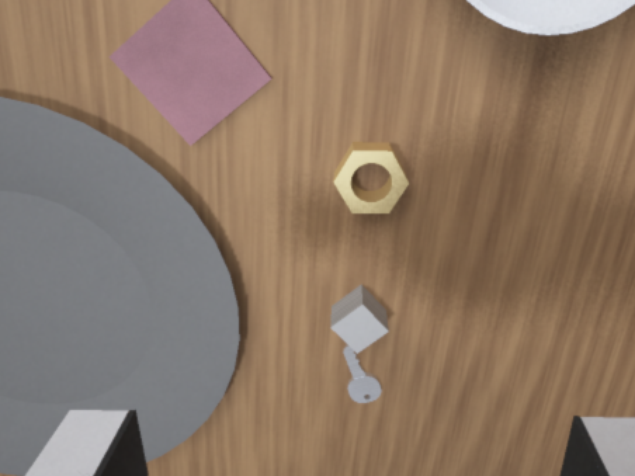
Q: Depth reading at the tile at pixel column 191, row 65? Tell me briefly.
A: Somewhere near 26.9 centimetres.
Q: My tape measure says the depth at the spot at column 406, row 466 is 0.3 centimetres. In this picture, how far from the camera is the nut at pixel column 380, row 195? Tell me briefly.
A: Depth: 28.3 centimetres.
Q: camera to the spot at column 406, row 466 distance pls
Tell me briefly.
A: That 0.3 centimetres doesn't fit this picture. I'd estimate 37 centimetres.
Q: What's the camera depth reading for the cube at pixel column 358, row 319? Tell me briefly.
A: Estimated at 29.9 centimetres.
